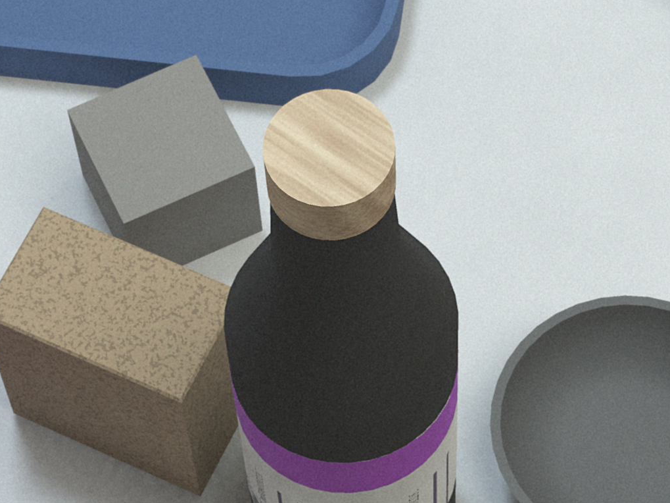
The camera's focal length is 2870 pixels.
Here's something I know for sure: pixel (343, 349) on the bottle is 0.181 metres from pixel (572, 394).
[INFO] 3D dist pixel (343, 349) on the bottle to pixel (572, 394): 0.181 metres
